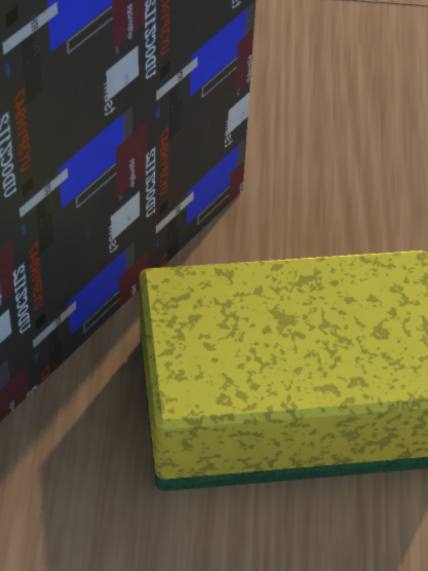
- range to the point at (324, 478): 47.6 centimeters
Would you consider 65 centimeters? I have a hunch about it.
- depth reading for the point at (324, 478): 47.6 centimeters
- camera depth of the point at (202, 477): 46.8 centimeters
